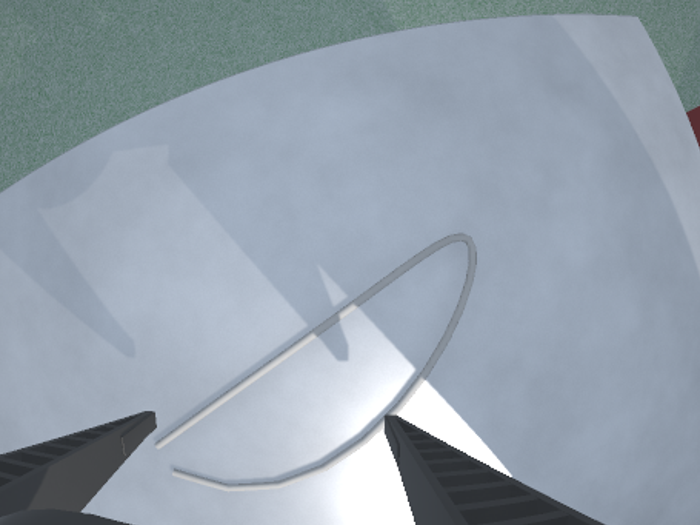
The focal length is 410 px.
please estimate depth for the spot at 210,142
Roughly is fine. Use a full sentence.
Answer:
Along the camera's viewing axis, the spot at 210,142 is 20 cm out.
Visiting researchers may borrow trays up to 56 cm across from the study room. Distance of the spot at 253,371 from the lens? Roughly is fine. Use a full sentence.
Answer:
The camera sees the spot at 253,371 at a depth of 19 cm.
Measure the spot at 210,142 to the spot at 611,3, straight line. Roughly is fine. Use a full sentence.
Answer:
The direct distance between the spot at 210,142 and the spot at 611,3 works out to 184 cm.
